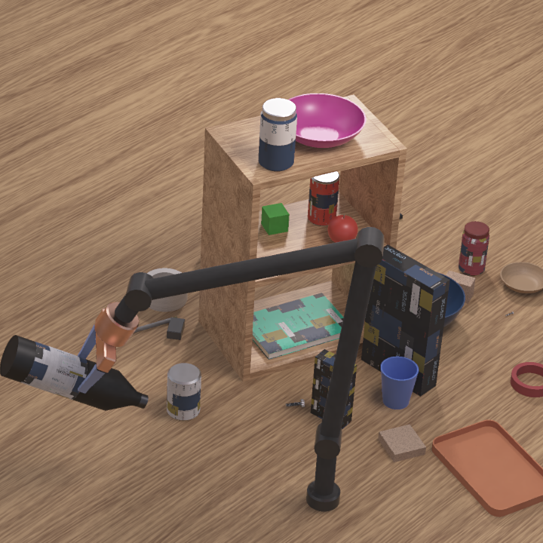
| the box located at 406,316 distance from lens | 4.25 m |
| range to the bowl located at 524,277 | 4.7 m |
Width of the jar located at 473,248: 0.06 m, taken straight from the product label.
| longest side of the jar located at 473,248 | 0.13 m |
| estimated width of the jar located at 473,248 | 0.06 m |
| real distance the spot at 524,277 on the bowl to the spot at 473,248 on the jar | 0.14 m |
